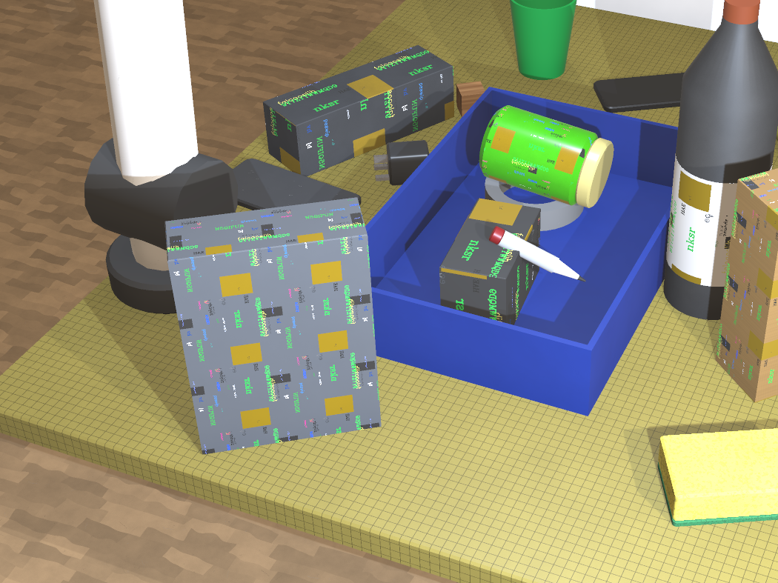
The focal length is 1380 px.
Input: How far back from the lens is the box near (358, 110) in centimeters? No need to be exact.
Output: About 151 cm
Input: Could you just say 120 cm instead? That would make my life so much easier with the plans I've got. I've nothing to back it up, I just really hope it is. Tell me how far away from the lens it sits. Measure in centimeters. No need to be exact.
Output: About 151 cm
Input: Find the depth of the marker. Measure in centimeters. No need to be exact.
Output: About 127 cm
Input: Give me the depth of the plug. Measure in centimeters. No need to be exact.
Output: About 147 cm
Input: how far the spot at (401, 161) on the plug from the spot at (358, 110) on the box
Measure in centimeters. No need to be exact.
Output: About 9 cm
